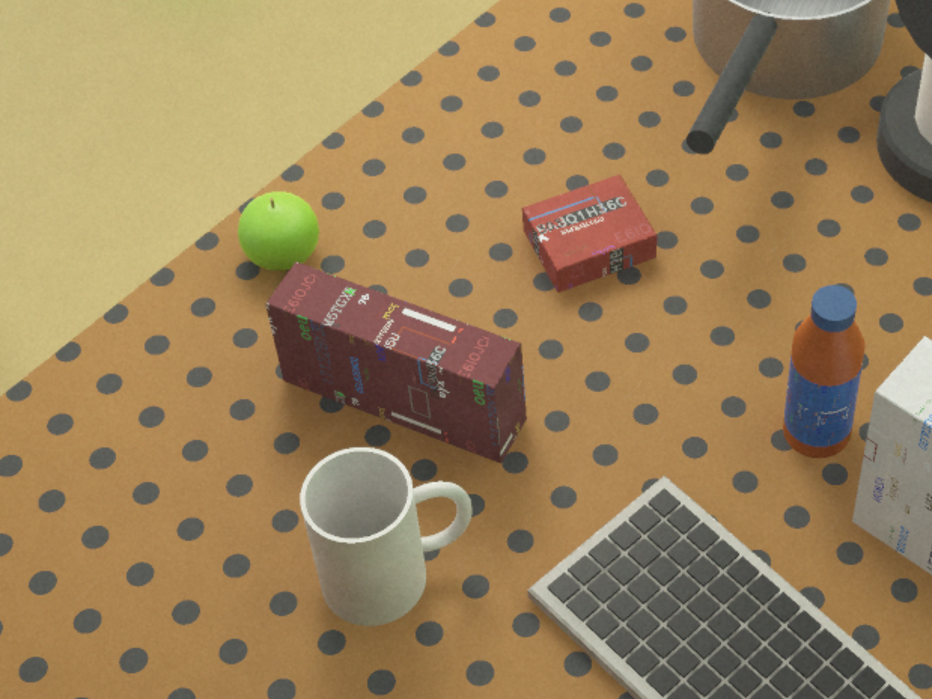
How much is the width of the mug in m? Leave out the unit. 0.1
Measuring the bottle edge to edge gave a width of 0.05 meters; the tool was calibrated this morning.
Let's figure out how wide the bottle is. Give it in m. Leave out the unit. 0.05
